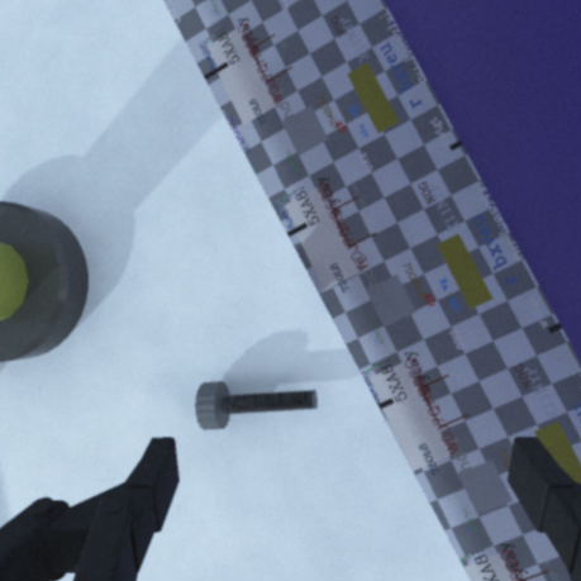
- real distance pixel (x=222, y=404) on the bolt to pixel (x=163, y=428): 4.7 centimeters
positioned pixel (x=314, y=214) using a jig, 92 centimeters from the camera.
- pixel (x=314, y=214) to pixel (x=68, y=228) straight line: 68.2 centimeters
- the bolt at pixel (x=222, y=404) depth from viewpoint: 23.2 centimeters
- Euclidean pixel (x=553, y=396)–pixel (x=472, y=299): 22.3 centimeters
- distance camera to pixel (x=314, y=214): 92 centimeters
